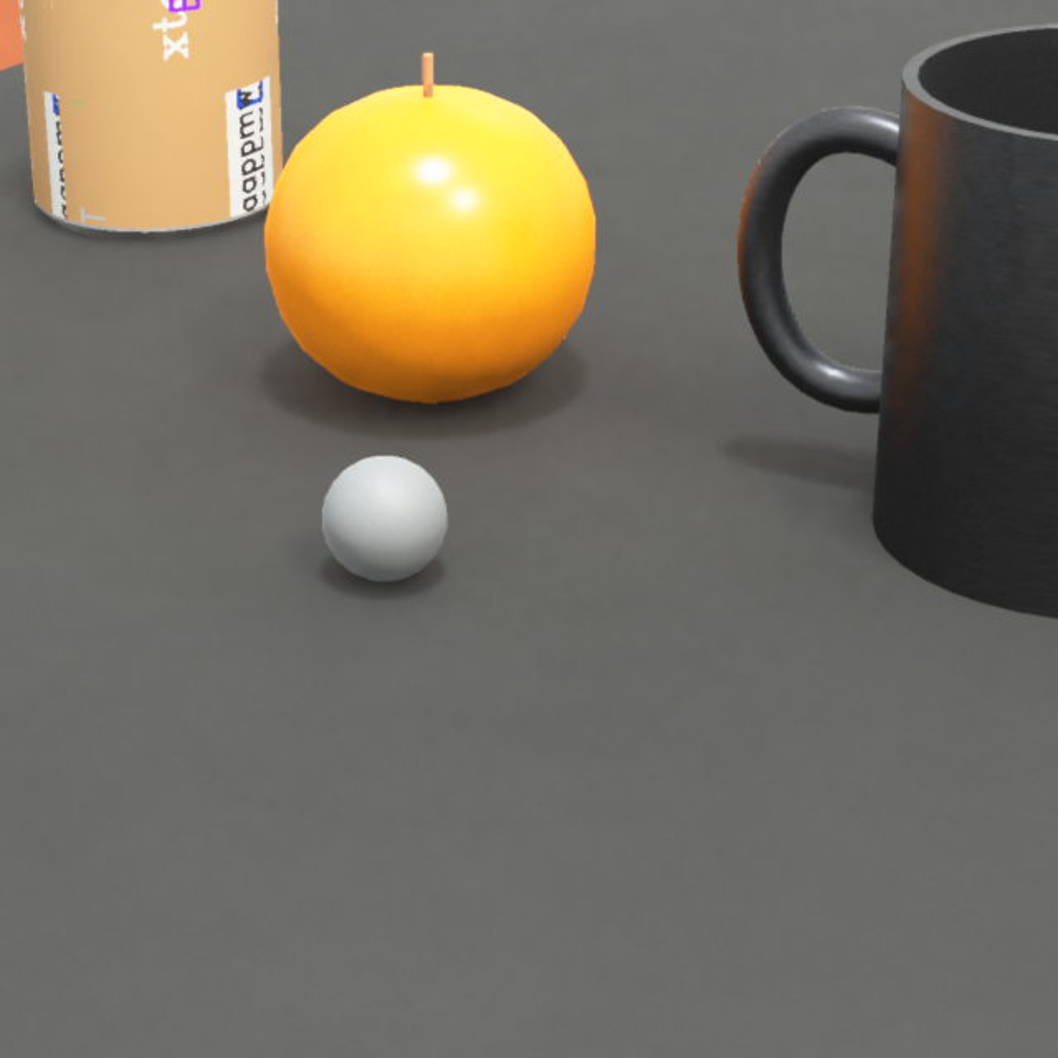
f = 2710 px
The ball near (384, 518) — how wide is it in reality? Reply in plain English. About 0.026 metres across.
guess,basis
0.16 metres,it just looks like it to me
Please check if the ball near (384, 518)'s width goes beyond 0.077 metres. no
